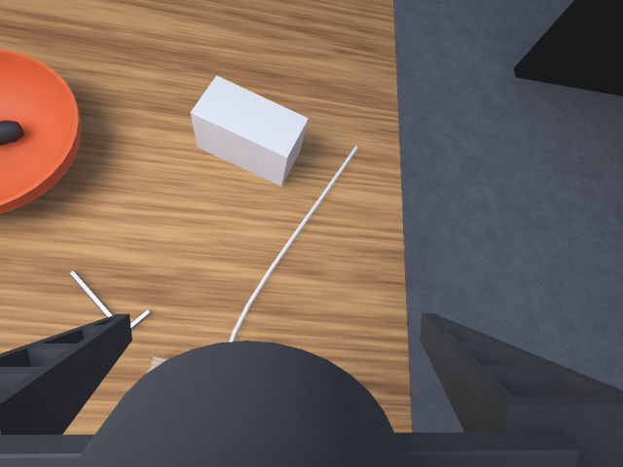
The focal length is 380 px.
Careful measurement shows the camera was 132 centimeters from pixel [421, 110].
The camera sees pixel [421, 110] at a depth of 132 centimeters.
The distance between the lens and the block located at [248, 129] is 30 centimeters.
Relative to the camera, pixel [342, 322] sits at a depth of 31 centimeters.
